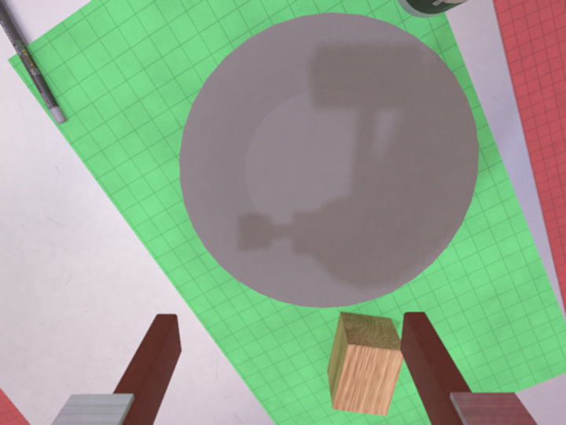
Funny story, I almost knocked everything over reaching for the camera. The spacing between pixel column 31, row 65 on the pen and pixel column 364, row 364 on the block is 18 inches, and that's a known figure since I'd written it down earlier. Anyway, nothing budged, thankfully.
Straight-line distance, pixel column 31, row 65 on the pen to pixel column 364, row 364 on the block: 18 inches.
